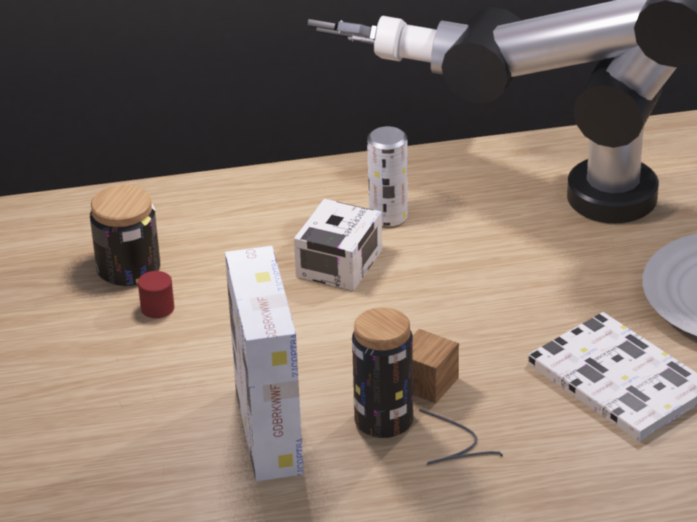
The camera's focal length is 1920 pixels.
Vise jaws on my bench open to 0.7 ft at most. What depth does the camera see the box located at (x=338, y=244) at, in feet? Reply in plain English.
8.2 ft from the camera.

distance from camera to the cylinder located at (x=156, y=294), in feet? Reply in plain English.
8 ft from the camera.

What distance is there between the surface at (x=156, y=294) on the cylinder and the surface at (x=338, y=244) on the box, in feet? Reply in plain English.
That's roughly 0.8 ft.

